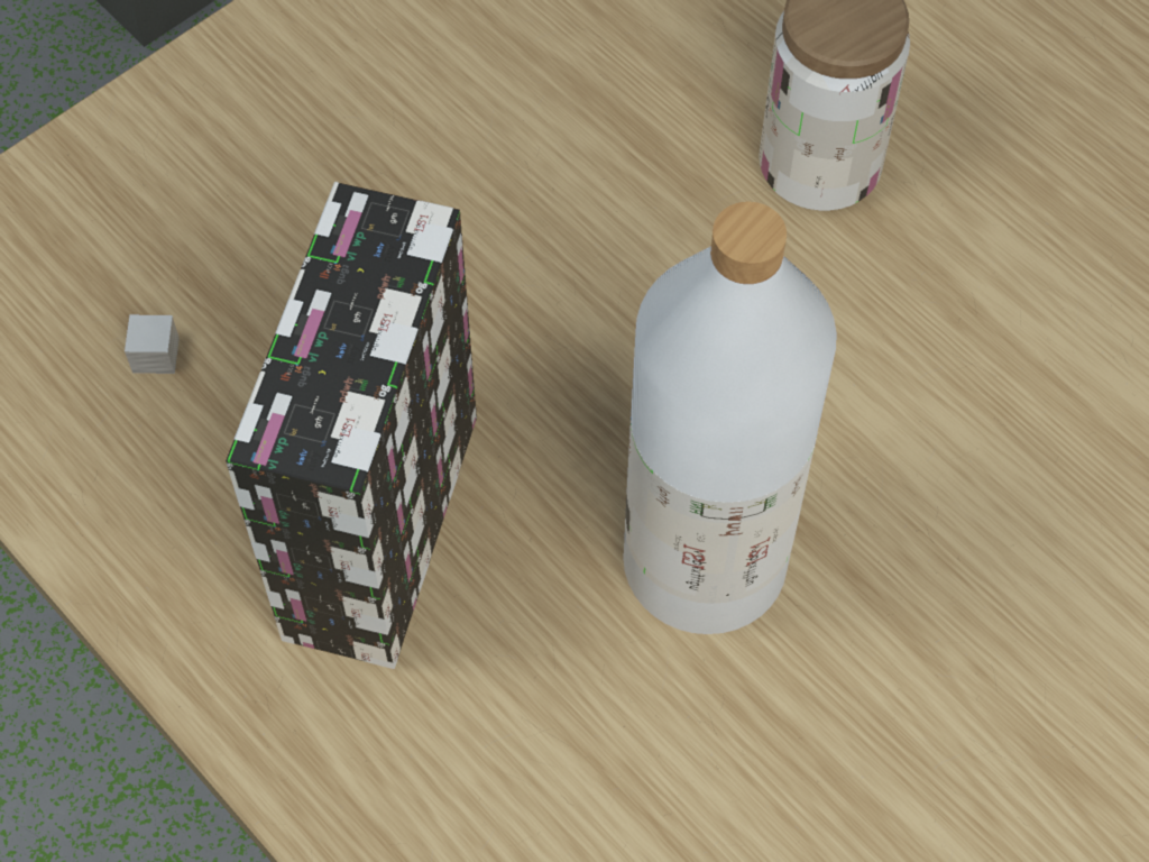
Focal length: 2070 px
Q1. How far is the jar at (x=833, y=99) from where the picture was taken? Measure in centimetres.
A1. 112.1

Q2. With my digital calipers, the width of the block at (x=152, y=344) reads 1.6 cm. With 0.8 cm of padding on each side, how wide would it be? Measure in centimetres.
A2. 3.2

